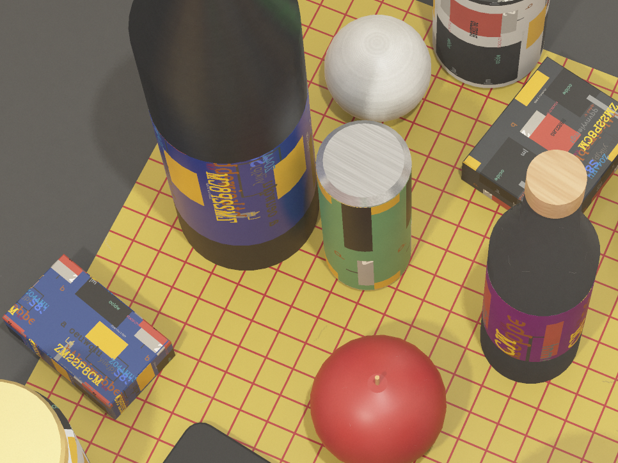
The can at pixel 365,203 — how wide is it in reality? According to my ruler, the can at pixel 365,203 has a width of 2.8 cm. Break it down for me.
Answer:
Real size = 2.8 cm (as stated)
No estimate is needed, so the answer is 2.8 cm.
